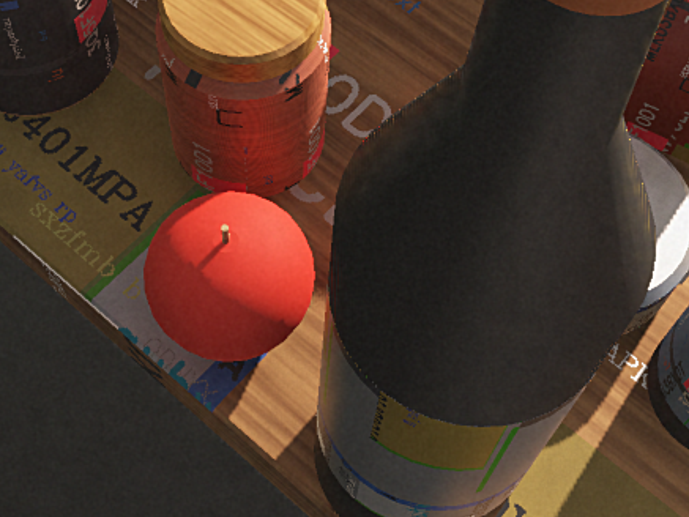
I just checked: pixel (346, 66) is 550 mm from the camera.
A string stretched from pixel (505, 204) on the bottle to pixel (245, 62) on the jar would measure 204 mm.
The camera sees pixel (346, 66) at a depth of 550 mm.
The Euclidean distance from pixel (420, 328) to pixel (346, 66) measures 300 mm.
